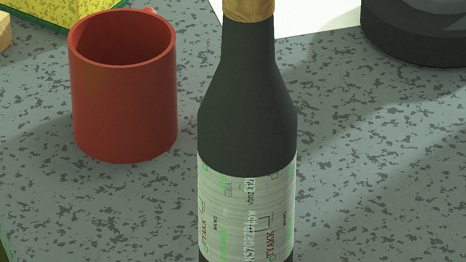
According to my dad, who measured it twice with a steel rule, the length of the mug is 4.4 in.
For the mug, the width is 2.9 in.
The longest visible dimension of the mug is 4.4 in.
